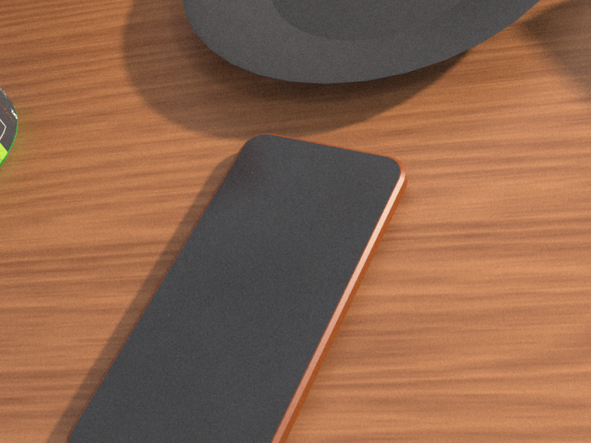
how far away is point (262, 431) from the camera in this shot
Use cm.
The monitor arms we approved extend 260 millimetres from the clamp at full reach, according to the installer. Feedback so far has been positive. Roughly 29.5 cm.
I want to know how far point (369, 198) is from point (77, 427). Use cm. Roughly 14.1 cm.
